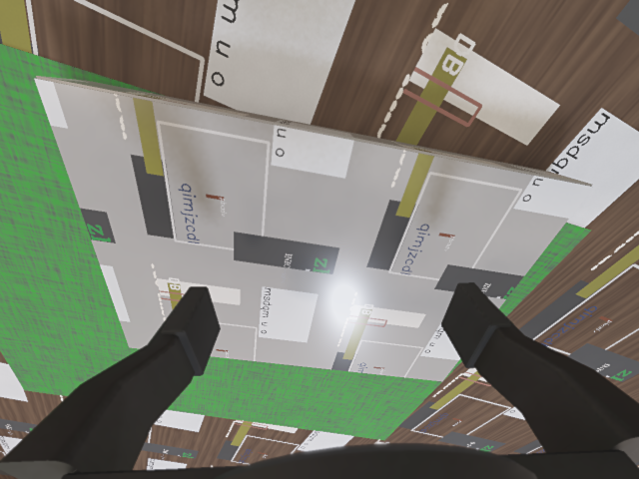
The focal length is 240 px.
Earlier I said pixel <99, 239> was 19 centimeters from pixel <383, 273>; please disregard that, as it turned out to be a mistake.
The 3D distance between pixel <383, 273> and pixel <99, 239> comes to 16 centimeters.
